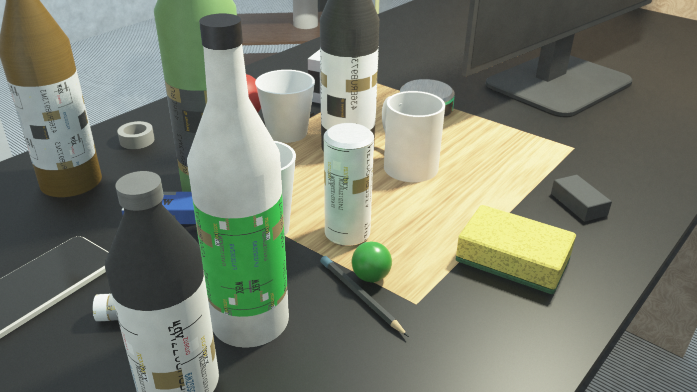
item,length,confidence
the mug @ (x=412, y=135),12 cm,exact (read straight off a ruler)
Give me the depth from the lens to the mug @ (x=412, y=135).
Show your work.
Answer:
True size ≈ 12.0 cm (as stated)
Opposite edges: (406, 181), (415, 91)
Size in the image = √((415 - 406)² + (181 - 91)²) = 90 px
Focal length ≈ 650 px
Distance = focal length · true size / size in the image = 650 · 12.0 / 90 = 86.7 cm
